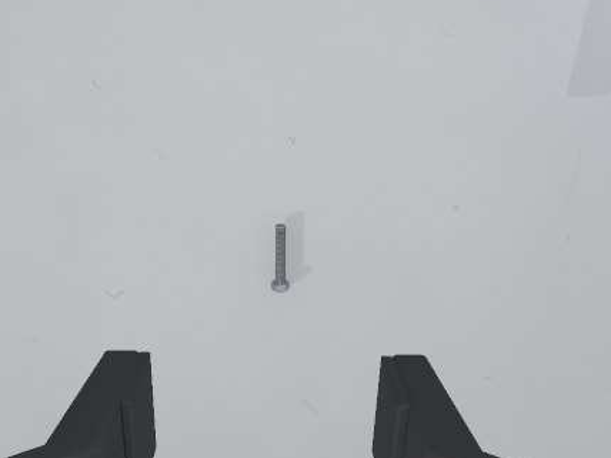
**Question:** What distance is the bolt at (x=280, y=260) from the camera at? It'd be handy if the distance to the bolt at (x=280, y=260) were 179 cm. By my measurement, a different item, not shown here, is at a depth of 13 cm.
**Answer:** 16 cm

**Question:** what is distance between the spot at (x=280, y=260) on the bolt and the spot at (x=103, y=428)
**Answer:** 8 cm

